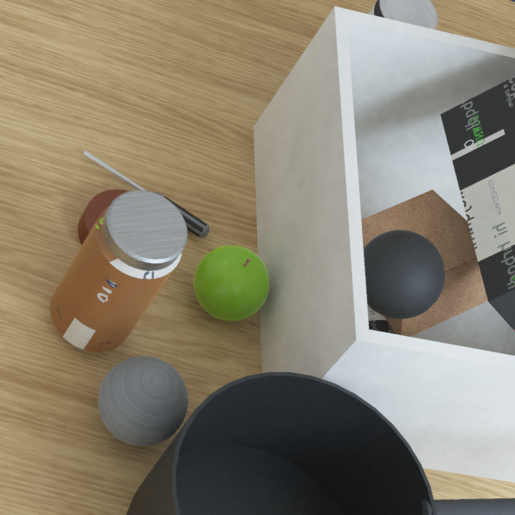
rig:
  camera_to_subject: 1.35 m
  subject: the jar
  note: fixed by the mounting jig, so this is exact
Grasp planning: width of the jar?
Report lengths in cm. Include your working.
Distance from the camera = 135.0 cm (given)
Edges: (82, 246), (155, 295)
Size in pixels = sqrt((155 - 82)^2 + (295 - 246)^2) = 88 px
Focal length: about 1900 px
Physical size = distance from the camera * size in pixels / focal length = 135.0 * 88 / 1900 = 6.3 cm
